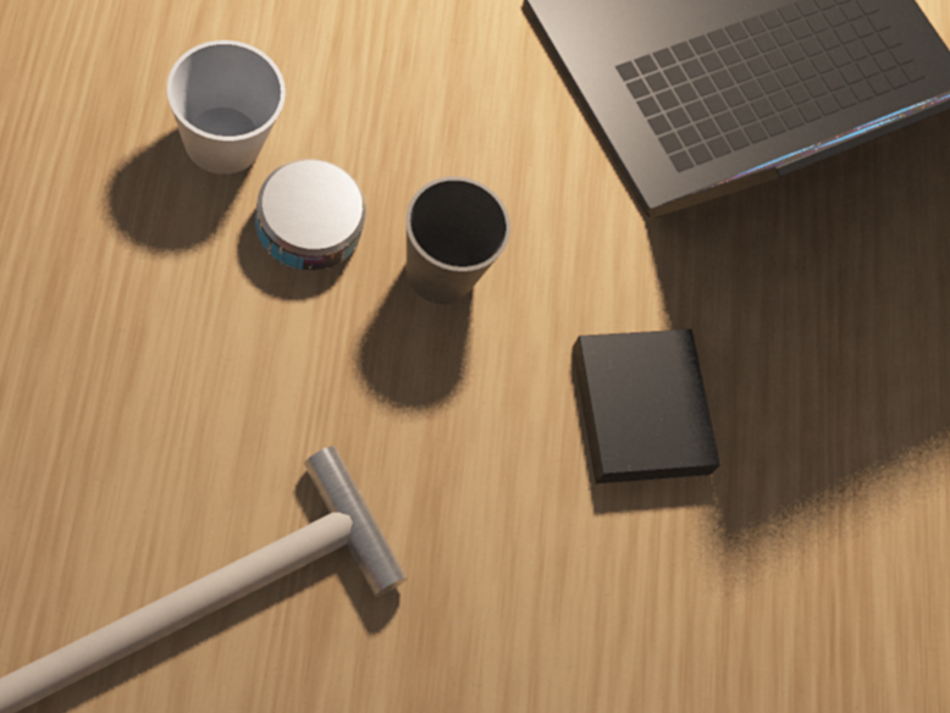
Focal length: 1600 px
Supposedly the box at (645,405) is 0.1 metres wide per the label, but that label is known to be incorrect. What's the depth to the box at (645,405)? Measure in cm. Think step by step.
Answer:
Physical span ≈ 9.9 cm
Opposite edges: (583, 415), (705, 394)
Span in pixels = √((705 - 583)² + (415 - 394)²) = 124 px
Distance from the camera = focal length × physical span / span in pixels = 1600 × 9.9 / 124 = 127.7 cm
